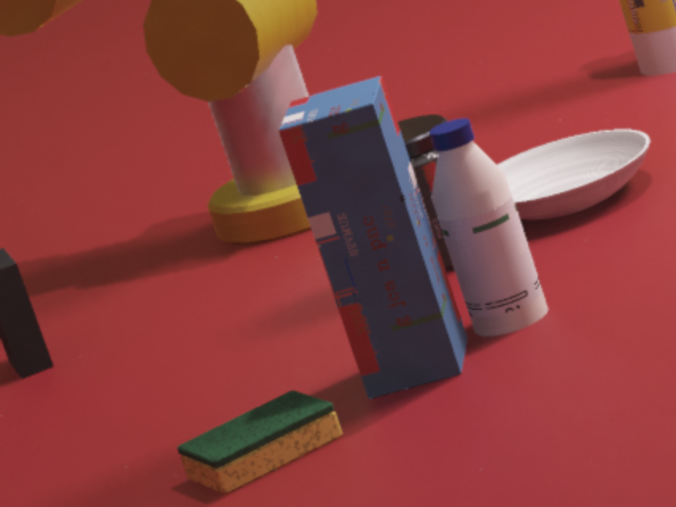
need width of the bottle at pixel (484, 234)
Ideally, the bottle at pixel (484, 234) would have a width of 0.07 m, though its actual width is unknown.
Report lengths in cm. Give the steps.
Depth: about 221.9 cm
Edges: (444, 238), (518, 214)
Size in pixels = sqrt((518 - 444)^2 + (238 - 214)^2) = 78 px
Focal length: about 3120 px
Real size = depth * size in pixels / focal length = 221.9 * 78 / 3120 = 5.5 cm
